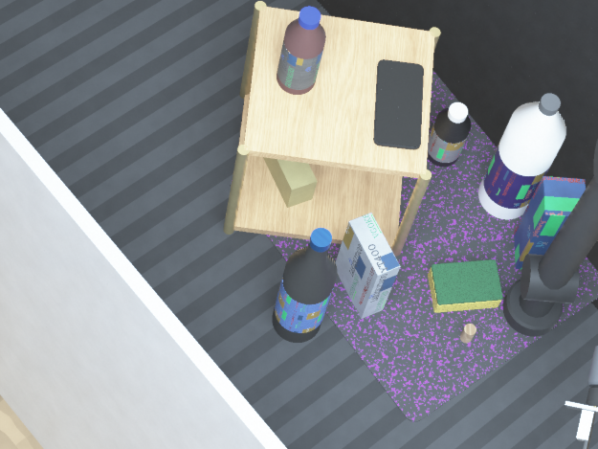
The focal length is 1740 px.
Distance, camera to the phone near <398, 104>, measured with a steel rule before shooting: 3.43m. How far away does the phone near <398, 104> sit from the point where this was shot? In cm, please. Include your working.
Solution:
Distance = 343.0 cm (your figure)
So the depth is 343.0 cm.
